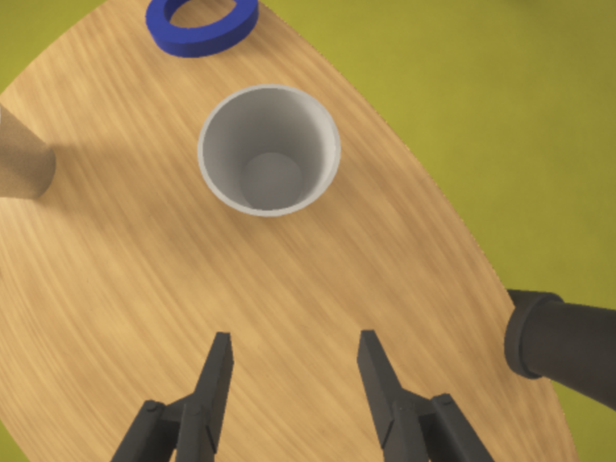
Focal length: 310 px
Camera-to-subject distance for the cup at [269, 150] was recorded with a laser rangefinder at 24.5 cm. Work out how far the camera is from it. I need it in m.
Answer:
0.245 m
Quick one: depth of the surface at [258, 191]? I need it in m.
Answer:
Approx. 0.244 m
